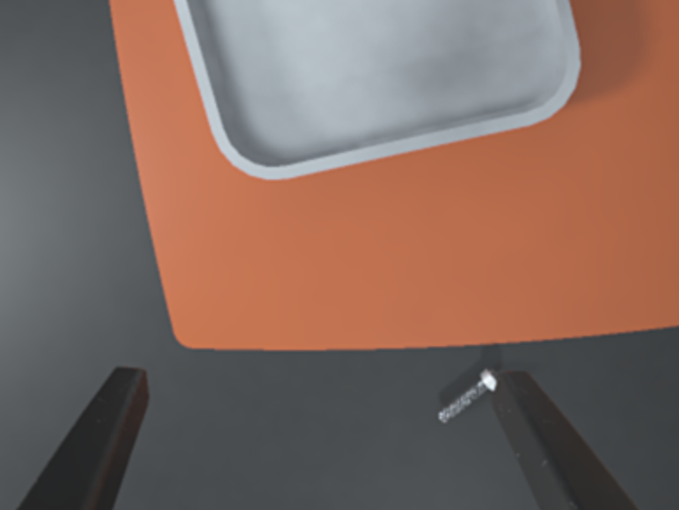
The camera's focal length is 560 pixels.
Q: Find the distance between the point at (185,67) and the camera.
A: 330 millimeters
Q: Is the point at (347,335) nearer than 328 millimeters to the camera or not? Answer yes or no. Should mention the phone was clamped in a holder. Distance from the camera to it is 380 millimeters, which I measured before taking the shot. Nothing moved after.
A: no
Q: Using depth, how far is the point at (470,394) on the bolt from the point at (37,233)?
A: 342 millimeters
